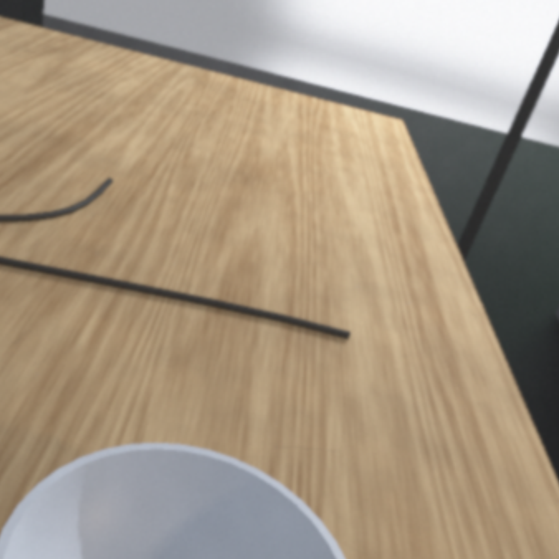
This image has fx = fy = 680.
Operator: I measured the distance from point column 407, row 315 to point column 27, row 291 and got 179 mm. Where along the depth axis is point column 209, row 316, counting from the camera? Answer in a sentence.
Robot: Point column 209, row 316 has a depth from the camera of 289 mm.
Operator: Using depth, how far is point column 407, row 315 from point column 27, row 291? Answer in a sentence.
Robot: From point column 407, row 315 to point column 27, row 291 it is 179 mm.
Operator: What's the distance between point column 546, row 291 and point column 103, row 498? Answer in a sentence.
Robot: Between point column 546, row 291 and point column 103, row 498, the distance is 1896 mm.
